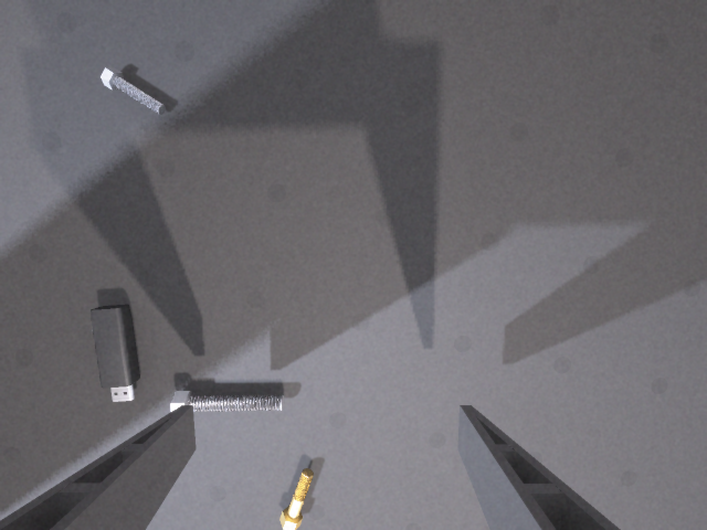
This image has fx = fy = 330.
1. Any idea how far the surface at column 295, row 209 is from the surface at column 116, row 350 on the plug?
~8.7 centimetres
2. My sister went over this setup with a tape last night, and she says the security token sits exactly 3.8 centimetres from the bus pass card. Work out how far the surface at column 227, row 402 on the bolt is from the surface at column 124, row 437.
~5 centimetres
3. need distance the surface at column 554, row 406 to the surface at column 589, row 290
~5.1 centimetres
